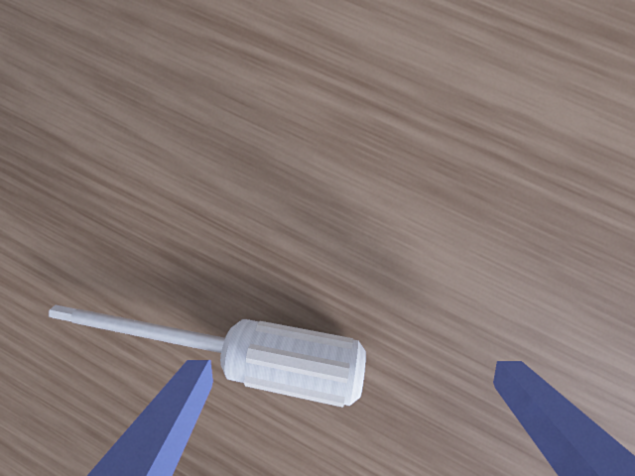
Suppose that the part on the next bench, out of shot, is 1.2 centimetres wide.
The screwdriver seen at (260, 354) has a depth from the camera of 10.2 centimetres.
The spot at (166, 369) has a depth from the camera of 13.1 centimetres.
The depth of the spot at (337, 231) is 11.7 centimetres.
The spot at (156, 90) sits 12.4 centimetres from the camera.
